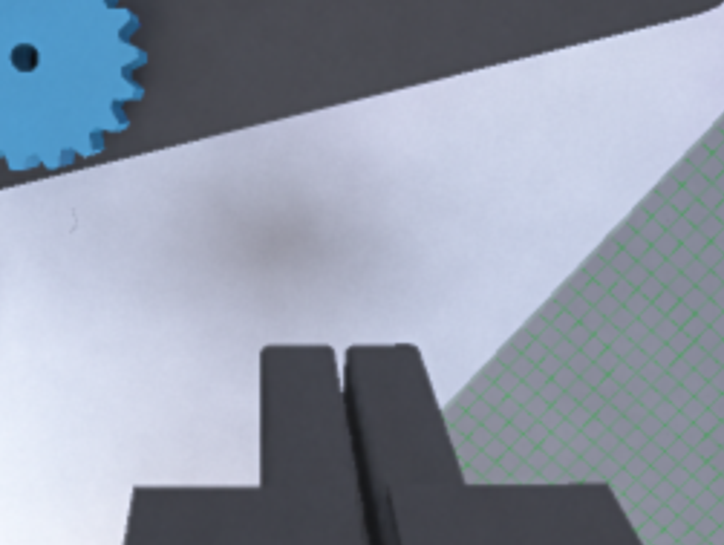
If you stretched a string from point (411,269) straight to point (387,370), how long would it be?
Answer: 10.2 cm.
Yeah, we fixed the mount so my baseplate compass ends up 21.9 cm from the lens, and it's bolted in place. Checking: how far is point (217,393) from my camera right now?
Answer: 18.9 cm.
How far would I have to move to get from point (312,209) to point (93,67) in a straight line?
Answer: 5.7 cm.
